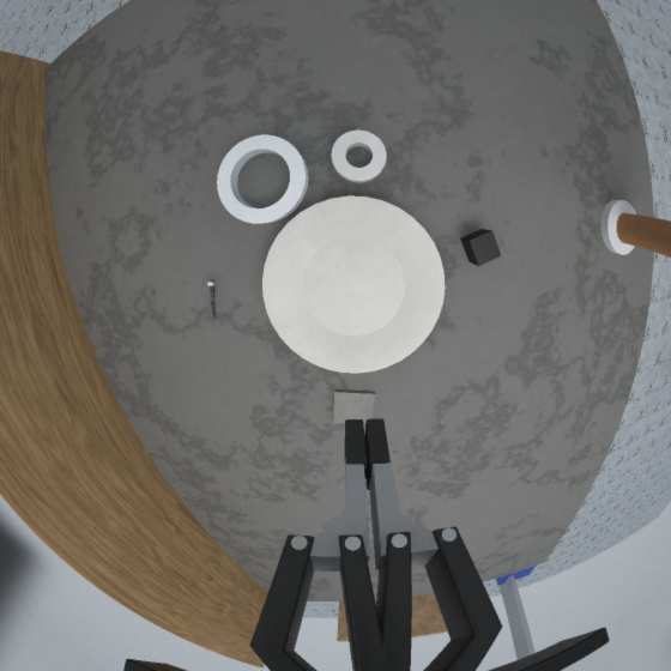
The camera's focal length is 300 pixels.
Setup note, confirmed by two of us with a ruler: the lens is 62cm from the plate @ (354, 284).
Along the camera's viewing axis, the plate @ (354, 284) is 62cm out.
